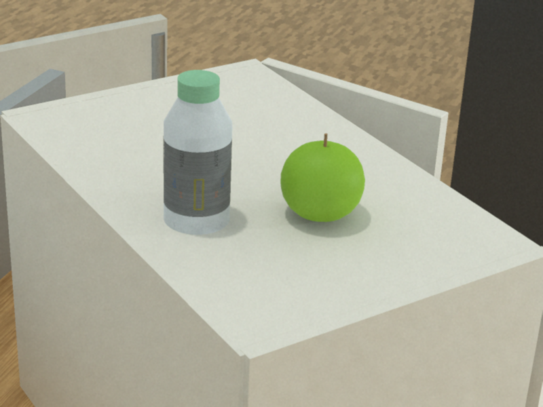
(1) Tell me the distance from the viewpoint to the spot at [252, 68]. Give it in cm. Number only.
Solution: 117.4
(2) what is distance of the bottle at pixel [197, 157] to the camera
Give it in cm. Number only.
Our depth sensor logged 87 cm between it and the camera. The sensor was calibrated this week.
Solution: 87
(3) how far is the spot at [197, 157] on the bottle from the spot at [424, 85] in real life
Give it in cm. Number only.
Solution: 339
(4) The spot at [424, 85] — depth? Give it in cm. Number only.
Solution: 419
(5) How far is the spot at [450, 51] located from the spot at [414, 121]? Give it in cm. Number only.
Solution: 342
